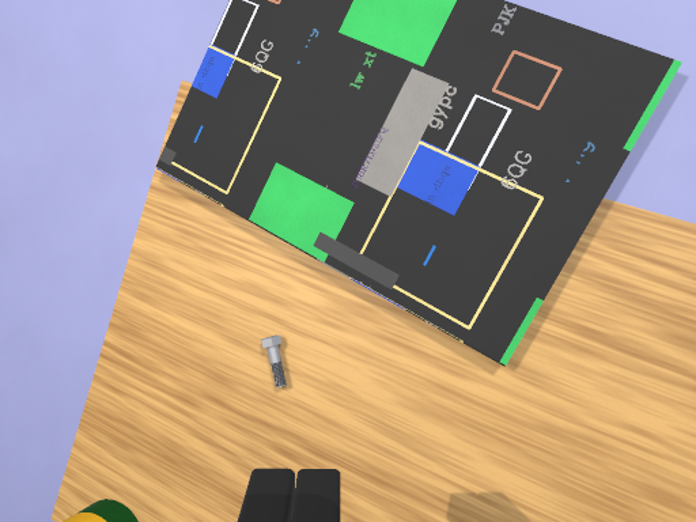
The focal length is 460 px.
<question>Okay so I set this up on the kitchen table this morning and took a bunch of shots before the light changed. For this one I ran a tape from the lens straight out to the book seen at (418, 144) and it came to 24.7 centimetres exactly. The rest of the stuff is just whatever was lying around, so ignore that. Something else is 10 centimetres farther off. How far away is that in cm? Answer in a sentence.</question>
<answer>Going by the figure you gave, it's 34.7 centimetres.</answer>
